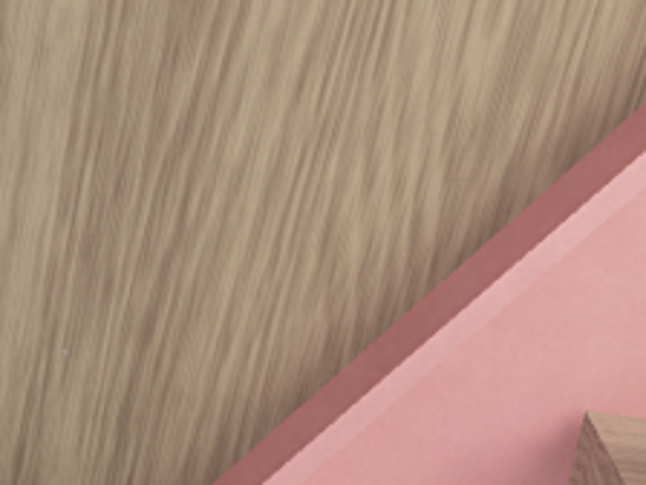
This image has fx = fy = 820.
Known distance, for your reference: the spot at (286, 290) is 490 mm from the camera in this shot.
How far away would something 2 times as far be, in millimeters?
980 mm

